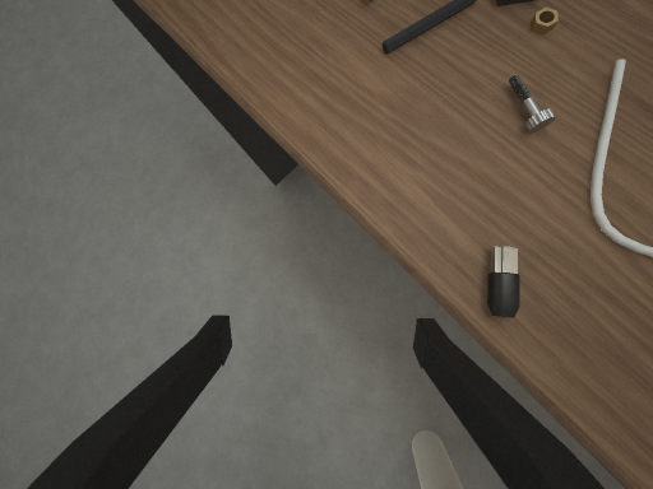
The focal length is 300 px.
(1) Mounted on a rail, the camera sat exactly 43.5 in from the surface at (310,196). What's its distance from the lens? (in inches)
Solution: 43.5 in
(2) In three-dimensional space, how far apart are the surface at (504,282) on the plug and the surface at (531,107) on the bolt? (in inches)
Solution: 4.3 in
